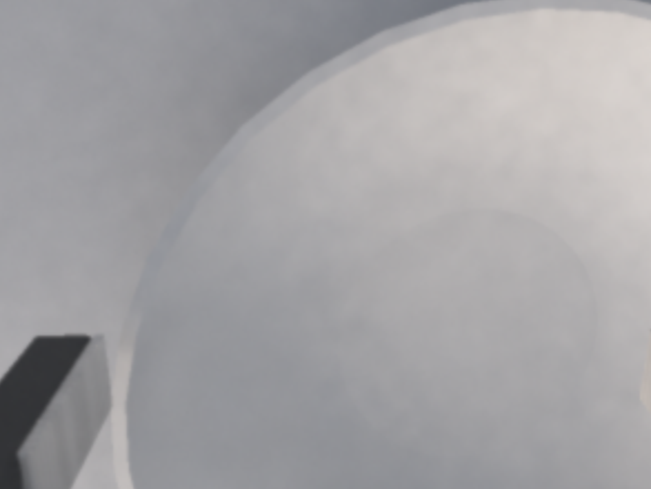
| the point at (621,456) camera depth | 214 mm |
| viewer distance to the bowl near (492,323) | 203 mm |
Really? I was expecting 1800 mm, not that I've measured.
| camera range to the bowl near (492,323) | 203 mm |
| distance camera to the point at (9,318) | 190 mm |
